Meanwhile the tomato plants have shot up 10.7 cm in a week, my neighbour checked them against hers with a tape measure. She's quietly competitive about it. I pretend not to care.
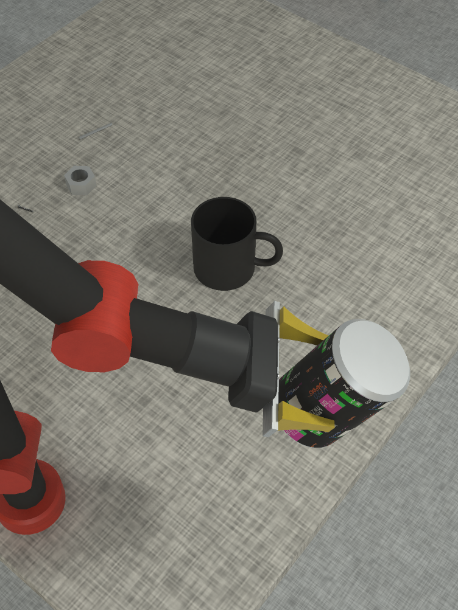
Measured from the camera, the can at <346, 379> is 66.1 cm away.
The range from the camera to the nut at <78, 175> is 123.5 cm.
